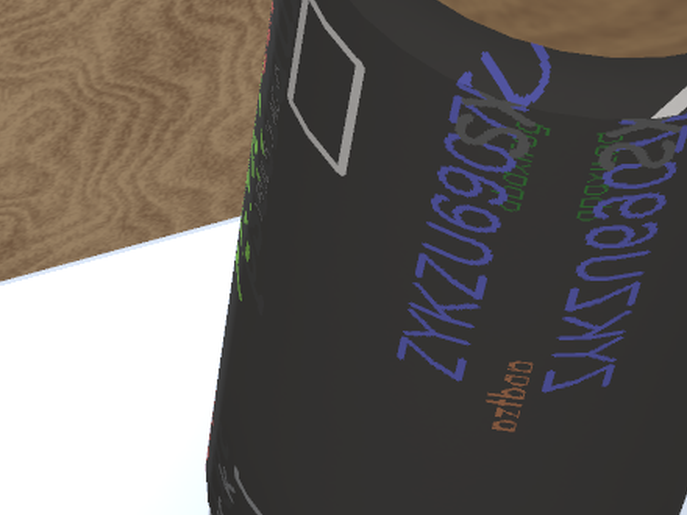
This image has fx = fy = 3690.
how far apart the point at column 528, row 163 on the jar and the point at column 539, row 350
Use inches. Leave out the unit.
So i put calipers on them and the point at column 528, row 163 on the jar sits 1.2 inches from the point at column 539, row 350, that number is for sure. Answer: 1.2
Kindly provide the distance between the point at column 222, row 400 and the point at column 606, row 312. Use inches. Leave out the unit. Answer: 2.7
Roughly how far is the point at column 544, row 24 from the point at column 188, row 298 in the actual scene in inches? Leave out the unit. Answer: 5.3
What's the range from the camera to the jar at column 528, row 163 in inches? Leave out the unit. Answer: 13.1
